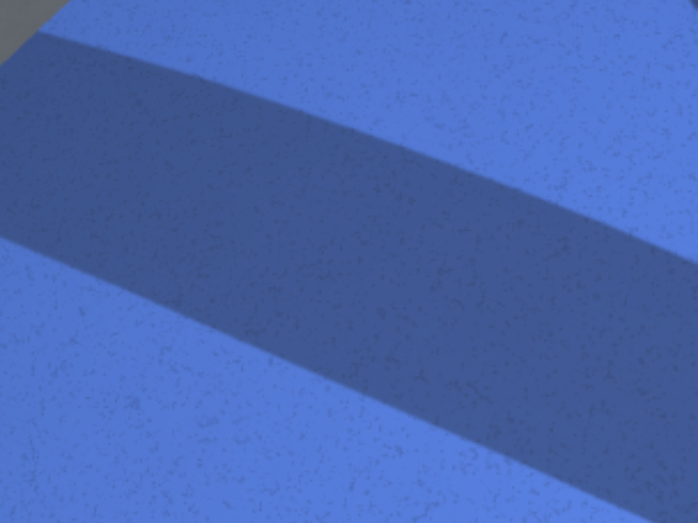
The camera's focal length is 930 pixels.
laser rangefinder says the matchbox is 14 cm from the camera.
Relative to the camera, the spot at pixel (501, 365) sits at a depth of 29.7 cm.
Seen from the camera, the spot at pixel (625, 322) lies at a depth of 29.4 cm.
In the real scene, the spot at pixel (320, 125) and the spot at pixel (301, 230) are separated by 4.5 cm, point to point.
